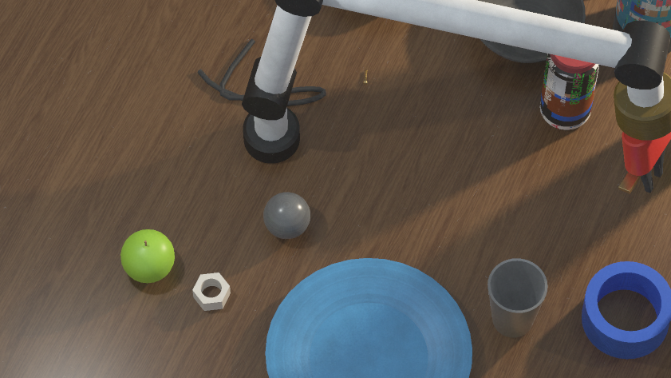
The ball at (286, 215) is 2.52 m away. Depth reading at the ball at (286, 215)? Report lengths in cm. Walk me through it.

Distance from the camera = 252.0 cm (your figure)
There's nothing to calculate: the depth is 252.0 cm.
